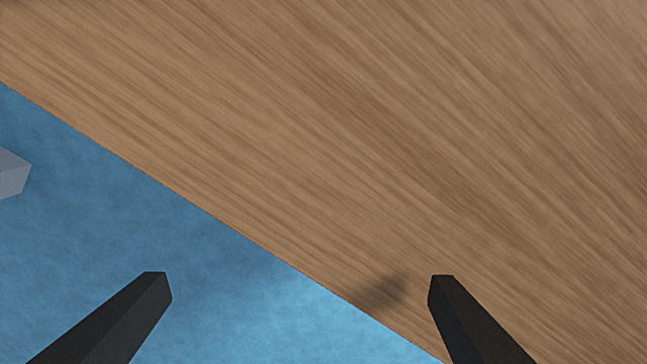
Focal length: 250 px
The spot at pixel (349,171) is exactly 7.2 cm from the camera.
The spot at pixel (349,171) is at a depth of 7.2 cm.
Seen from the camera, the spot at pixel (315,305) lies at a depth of 87.1 cm.
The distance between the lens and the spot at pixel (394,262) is 8.2 cm.
